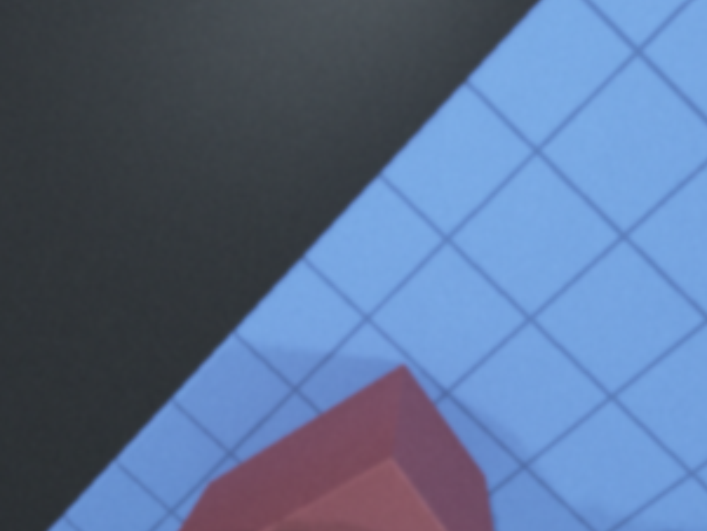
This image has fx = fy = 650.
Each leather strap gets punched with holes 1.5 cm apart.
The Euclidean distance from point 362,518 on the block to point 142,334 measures 87.2 cm.
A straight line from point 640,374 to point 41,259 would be 94.5 cm long.
